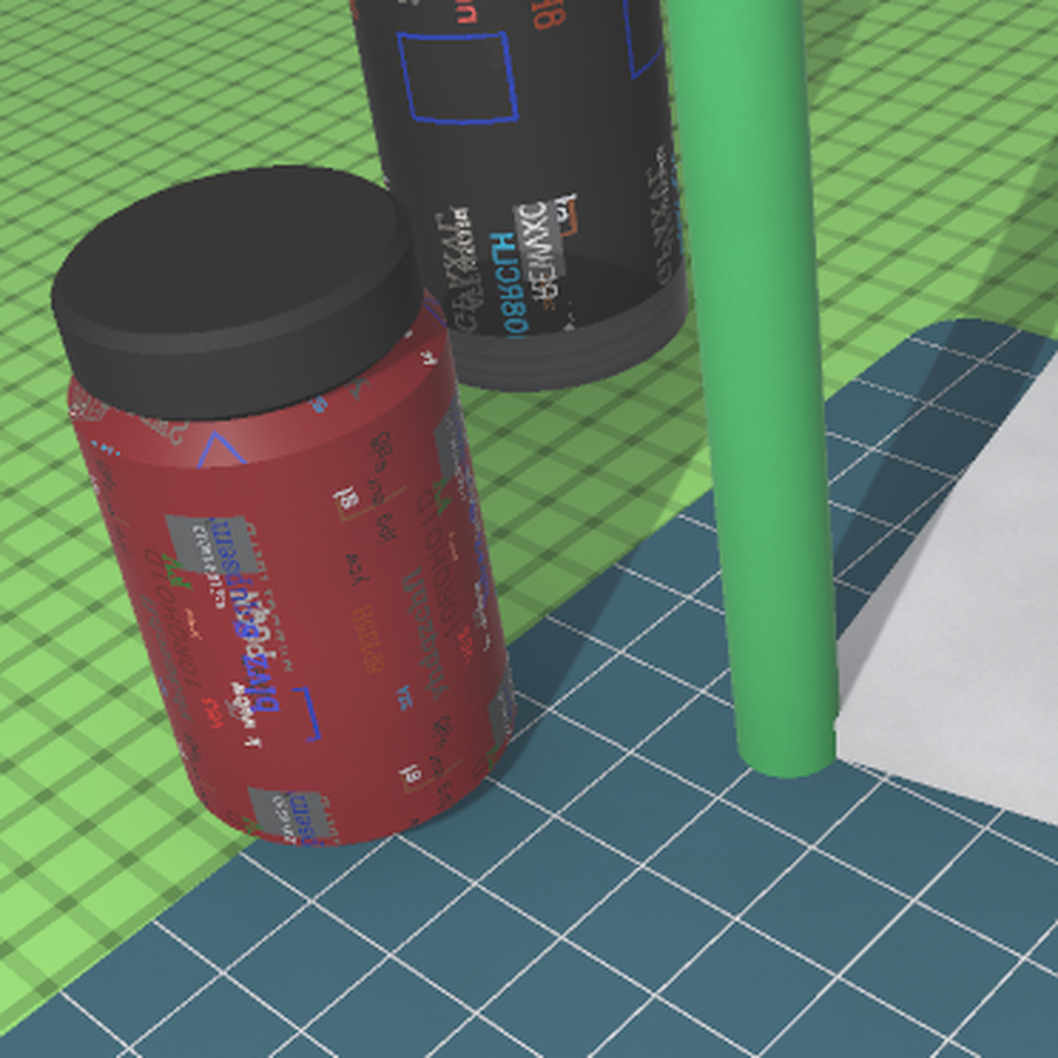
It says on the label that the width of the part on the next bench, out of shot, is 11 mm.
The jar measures 58 mm across.
